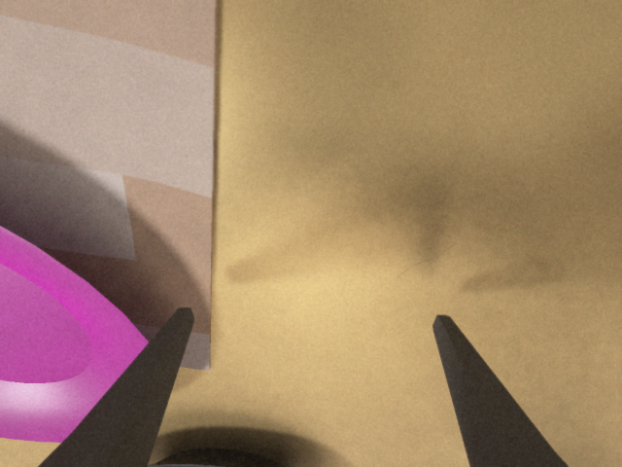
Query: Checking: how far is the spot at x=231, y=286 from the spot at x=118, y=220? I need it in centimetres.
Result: 4.5 cm
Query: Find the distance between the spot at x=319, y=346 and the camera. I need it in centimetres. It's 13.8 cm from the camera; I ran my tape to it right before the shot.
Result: 13.8 cm
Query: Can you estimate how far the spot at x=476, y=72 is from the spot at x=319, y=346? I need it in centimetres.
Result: 11.8 cm
